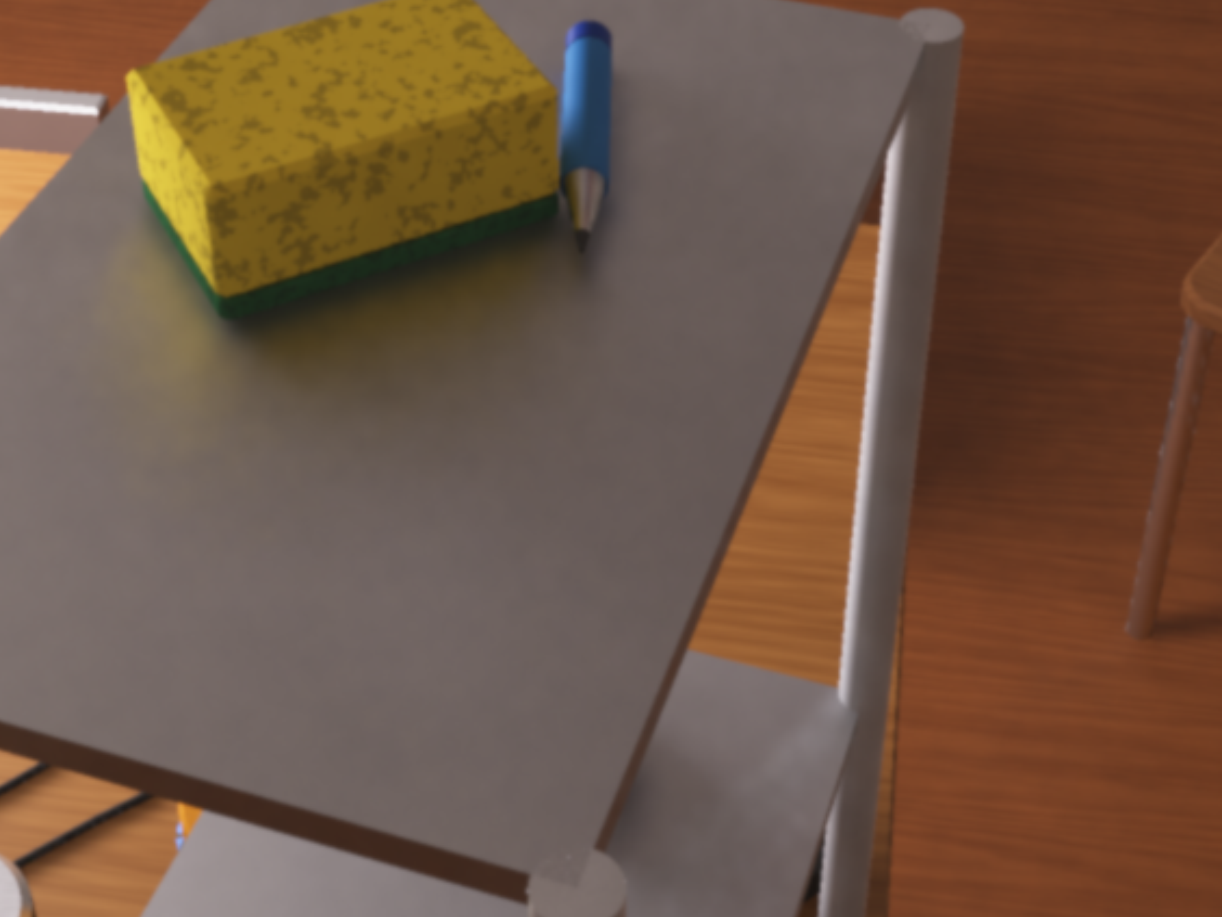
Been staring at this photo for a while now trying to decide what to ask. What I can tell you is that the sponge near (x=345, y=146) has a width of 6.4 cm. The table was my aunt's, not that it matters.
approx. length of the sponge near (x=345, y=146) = 10.1 cm
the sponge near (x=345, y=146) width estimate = 6.4 cm
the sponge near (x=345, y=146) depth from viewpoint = 50.7 cm
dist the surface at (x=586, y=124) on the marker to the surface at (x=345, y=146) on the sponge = 7.4 cm
